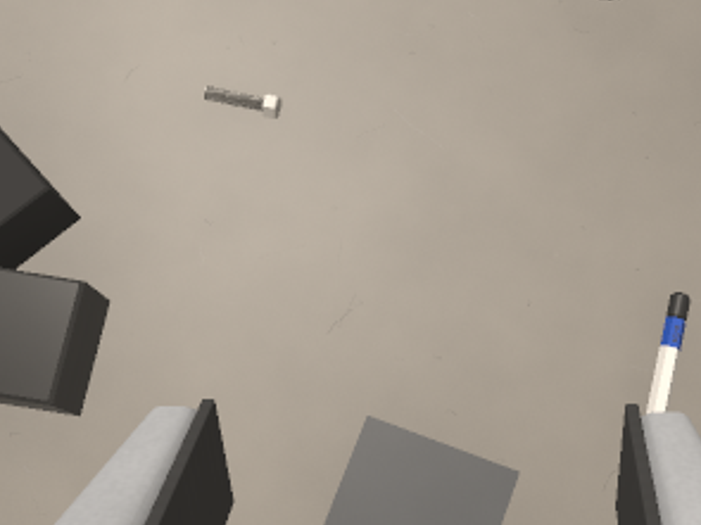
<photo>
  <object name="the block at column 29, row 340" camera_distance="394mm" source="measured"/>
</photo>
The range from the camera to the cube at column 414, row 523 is 336mm.
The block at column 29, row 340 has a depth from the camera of 394mm.
